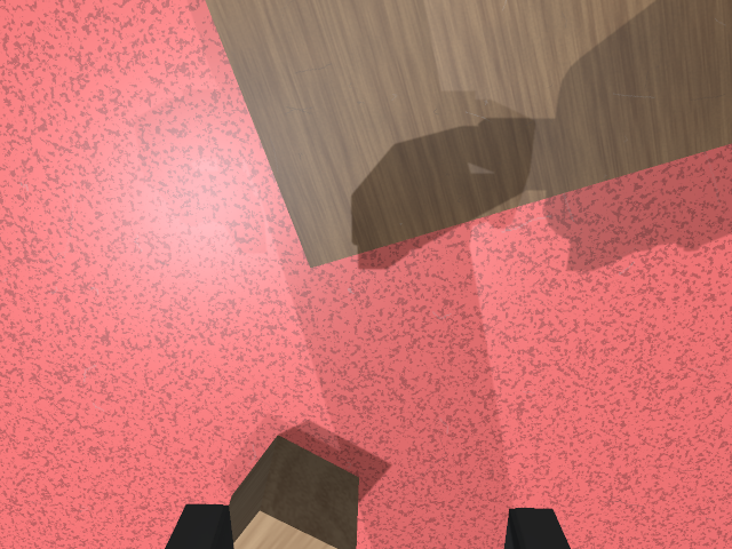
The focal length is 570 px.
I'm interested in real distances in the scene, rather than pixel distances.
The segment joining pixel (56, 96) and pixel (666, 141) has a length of 7.9 in.
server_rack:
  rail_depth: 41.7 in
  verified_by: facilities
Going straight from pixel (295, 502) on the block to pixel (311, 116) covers 5.6 in.
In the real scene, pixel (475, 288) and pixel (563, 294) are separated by 1.3 in, point to point.
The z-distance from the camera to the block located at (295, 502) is 8.5 in.
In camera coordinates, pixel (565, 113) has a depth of 7.4 in.
